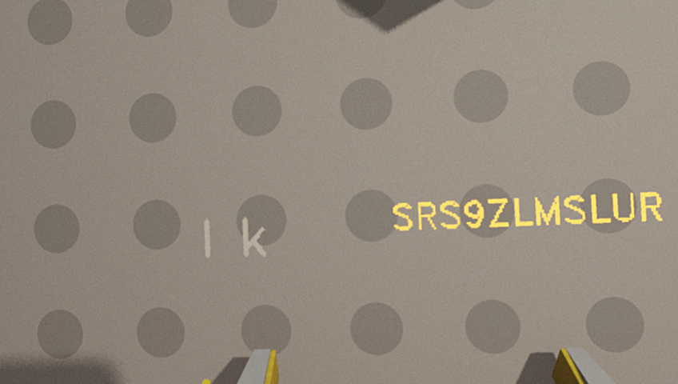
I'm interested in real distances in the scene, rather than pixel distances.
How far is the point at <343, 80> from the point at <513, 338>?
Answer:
The segment joining the point at <343, 80> and the point at <513, 338> has a length of 8.3 cm.
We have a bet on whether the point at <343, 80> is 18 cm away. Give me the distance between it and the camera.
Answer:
The point at <343, 80> has a depth from the camera of 12 cm.
